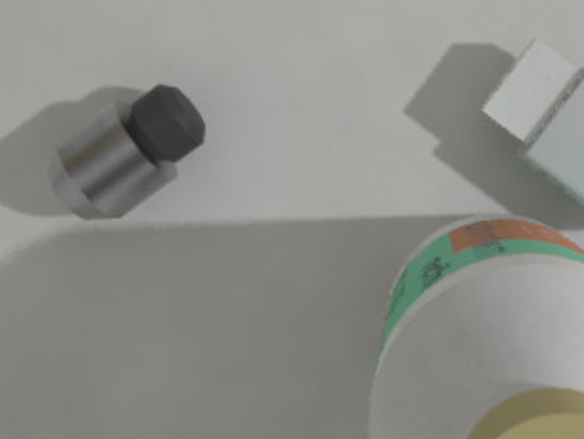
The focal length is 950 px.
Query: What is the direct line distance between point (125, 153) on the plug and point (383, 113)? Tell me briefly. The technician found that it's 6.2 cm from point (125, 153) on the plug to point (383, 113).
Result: Straight-line distance, point (125, 153) on the plug to point (383, 113): 6.2 cm.
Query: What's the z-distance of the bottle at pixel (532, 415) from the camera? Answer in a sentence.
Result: The camera is separated from the bottle at pixel (532, 415) by 12 cm.
